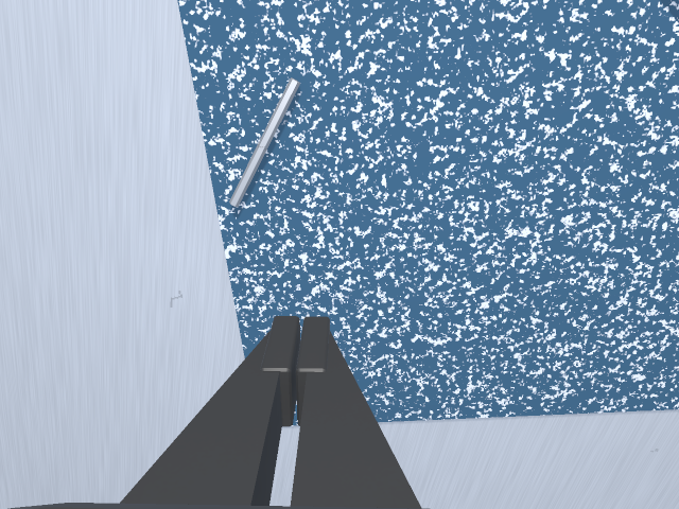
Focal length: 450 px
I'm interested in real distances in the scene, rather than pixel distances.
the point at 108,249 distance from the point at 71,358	5.3 cm
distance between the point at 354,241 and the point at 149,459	13.8 cm
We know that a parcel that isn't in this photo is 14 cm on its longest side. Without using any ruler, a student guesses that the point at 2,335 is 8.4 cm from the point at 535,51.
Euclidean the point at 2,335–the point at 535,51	21.6 cm
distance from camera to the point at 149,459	20.2 cm
